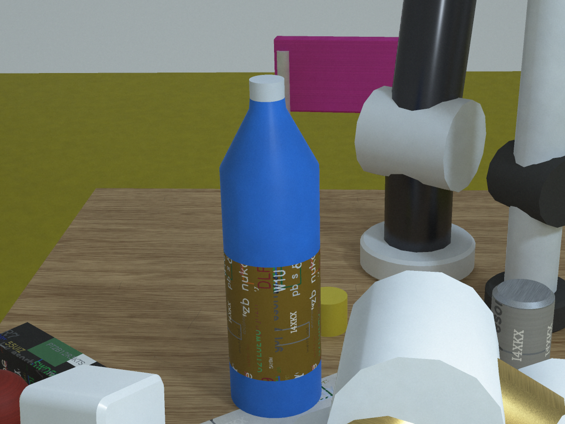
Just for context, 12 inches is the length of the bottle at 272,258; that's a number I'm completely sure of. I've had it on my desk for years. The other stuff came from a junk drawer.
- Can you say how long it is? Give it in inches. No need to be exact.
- 12 inches
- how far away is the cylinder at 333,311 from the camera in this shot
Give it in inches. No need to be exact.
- 39 inches
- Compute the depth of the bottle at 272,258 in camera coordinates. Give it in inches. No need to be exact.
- 32 inches
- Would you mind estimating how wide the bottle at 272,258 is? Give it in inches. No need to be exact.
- 3 inches
